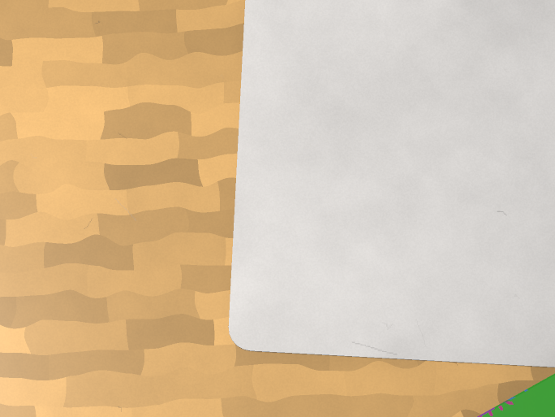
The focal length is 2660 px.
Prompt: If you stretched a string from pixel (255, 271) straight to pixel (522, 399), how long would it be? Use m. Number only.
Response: 0.147

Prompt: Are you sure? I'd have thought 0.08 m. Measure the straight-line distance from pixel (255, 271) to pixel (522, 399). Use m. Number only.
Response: 0.147

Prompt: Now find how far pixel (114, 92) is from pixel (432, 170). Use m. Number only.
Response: 0.149

